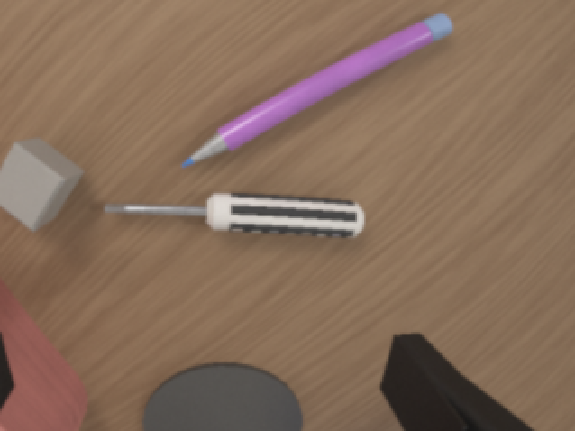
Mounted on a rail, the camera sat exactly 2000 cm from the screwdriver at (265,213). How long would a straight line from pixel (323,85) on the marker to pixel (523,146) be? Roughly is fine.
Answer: Around 13 cm
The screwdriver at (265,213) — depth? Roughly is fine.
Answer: It looks closer to 17 cm, so I'd double-check that 2000 cm.
